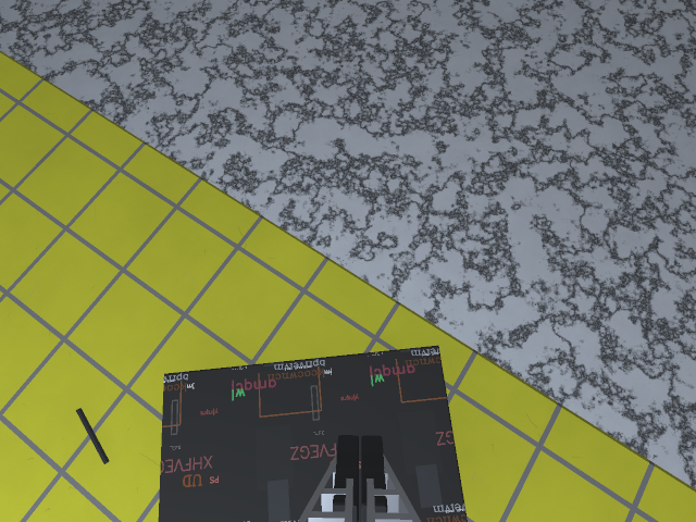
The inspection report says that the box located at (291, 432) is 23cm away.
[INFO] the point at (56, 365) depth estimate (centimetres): 28
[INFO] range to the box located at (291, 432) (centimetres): 23
